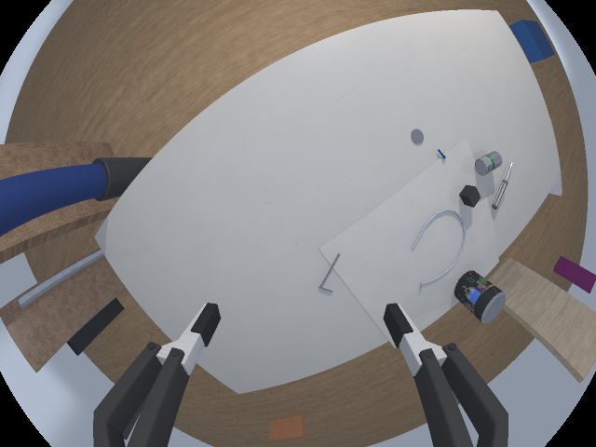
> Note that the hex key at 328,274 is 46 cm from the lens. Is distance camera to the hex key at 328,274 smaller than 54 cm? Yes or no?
yes
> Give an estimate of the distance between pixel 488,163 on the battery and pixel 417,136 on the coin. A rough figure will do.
22 cm
